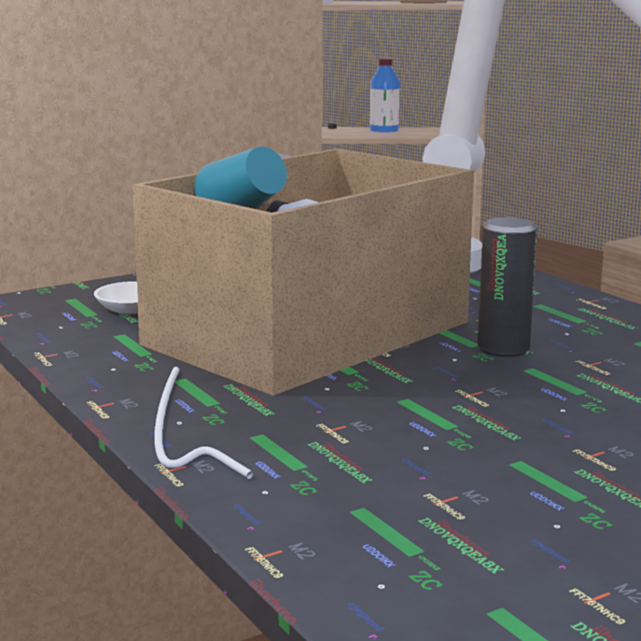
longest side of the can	5.5in
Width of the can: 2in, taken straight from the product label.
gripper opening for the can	2in
